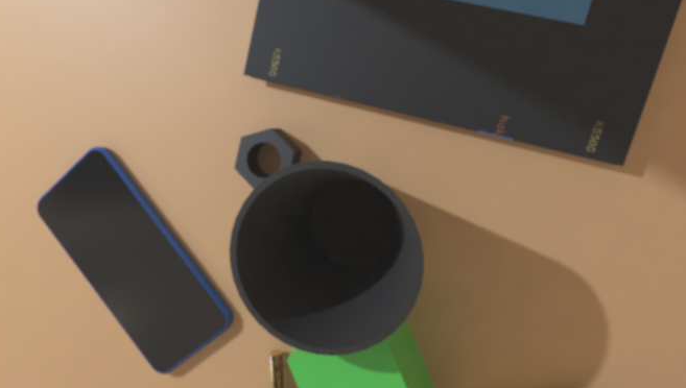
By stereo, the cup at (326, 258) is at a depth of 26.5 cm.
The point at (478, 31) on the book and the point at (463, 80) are 2.5 cm apart.
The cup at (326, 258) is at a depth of 26.5 cm.
